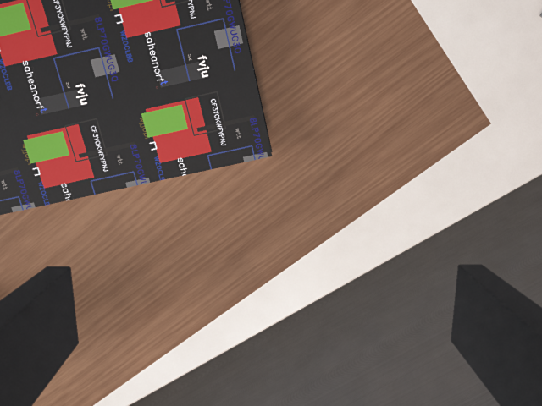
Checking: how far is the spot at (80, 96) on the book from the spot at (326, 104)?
177 millimetres
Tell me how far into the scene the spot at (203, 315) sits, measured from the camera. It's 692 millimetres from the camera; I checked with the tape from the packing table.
692 millimetres
